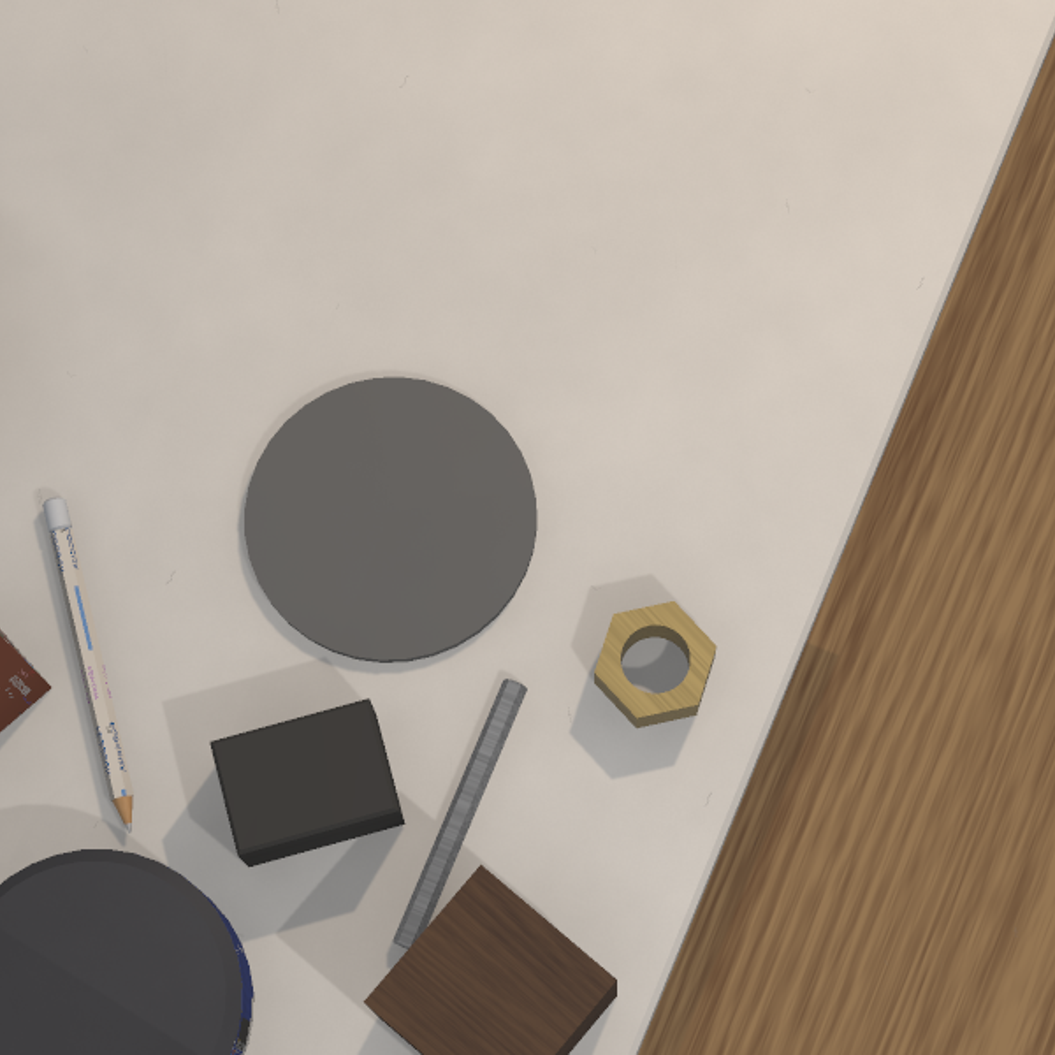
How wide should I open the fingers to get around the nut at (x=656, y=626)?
About 32mm.
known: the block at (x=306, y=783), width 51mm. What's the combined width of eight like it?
408mm.
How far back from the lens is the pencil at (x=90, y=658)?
About 894mm.
